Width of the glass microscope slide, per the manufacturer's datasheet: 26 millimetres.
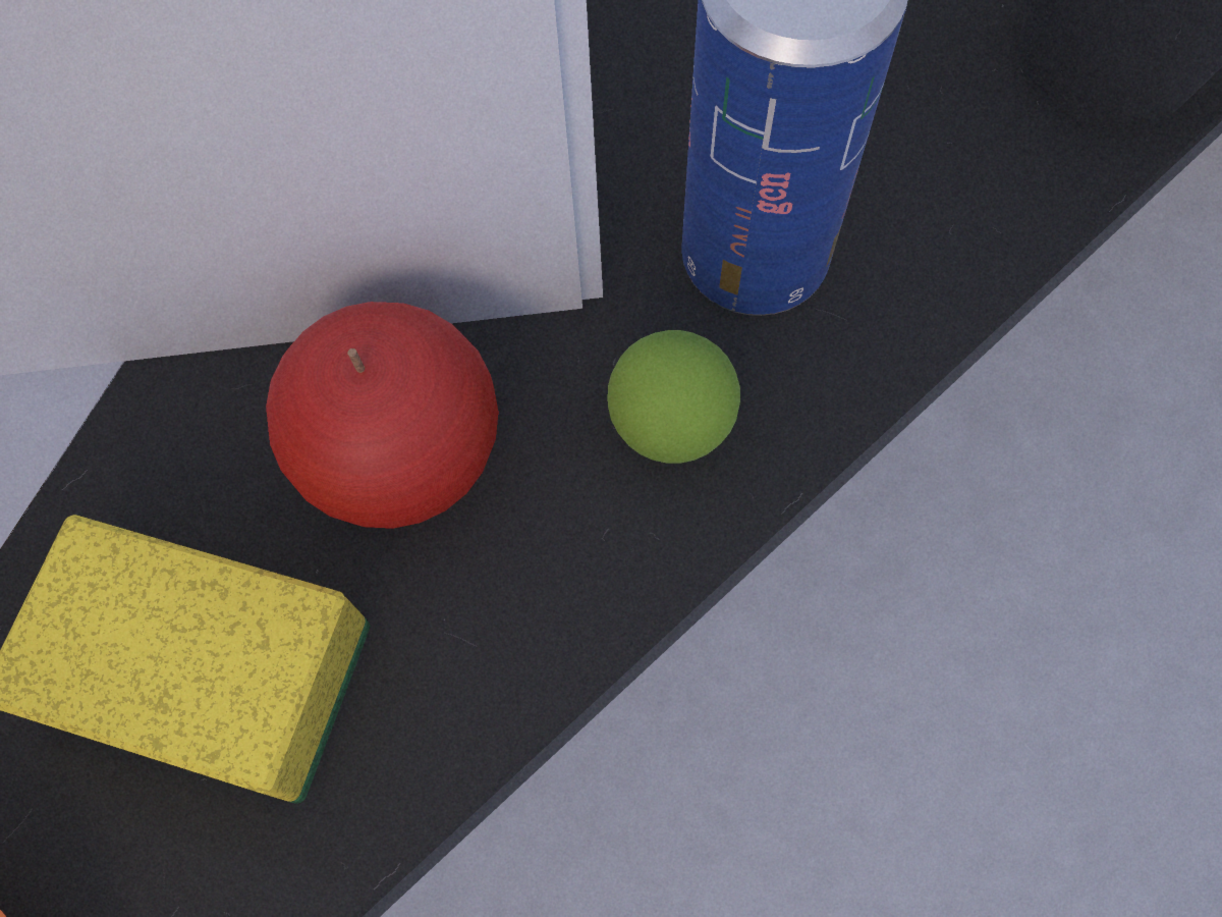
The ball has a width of 41 millimetres.
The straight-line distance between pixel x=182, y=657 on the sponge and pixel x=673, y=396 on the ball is 161 millimetres.
